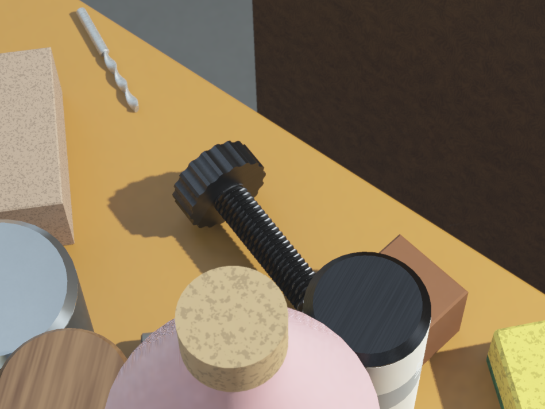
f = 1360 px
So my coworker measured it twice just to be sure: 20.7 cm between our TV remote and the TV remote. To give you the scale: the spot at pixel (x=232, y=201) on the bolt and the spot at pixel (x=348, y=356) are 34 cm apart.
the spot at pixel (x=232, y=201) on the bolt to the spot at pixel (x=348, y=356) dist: 34 cm
